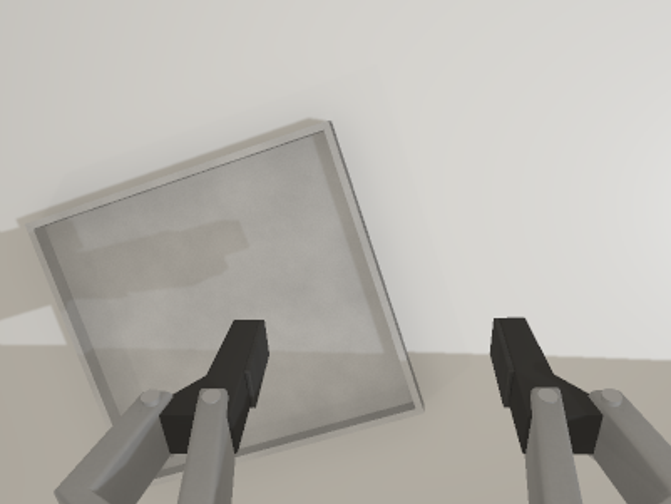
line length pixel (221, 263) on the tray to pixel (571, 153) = 7.4 inches
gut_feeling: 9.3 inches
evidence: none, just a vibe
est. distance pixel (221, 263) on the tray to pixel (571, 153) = 7.4 inches
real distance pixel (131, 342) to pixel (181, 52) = 6.2 inches
